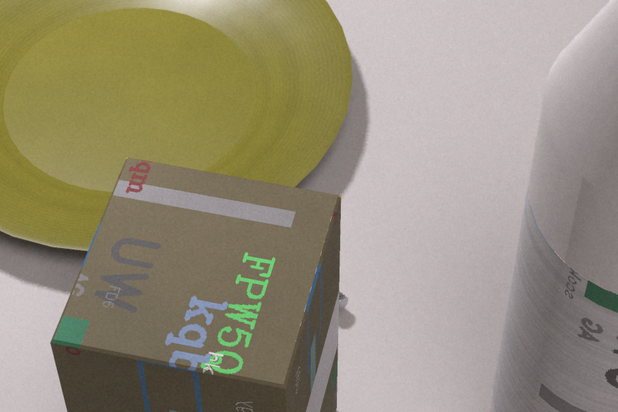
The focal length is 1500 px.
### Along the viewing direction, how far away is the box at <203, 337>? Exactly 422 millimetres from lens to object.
422 millimetres

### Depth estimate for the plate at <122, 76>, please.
About 653 millimetres

